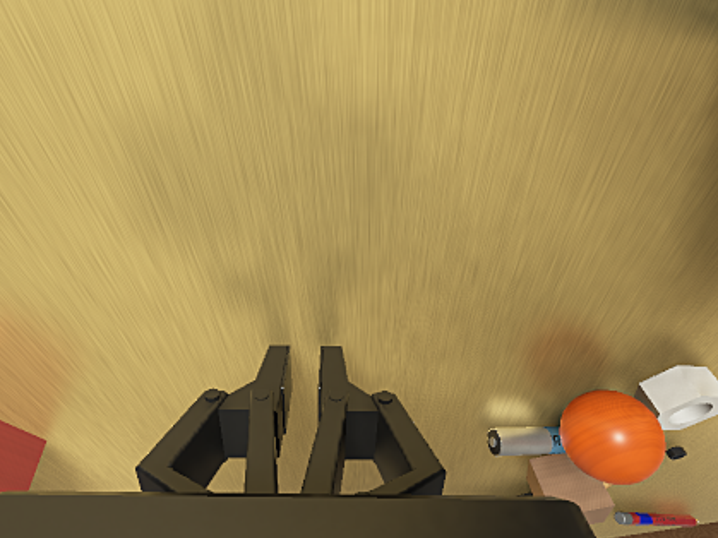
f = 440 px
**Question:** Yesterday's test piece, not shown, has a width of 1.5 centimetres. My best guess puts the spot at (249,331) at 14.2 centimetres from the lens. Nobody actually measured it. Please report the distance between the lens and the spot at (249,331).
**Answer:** About 15.3 centimetres

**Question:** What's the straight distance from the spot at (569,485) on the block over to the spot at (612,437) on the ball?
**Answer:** About 9 centimetres

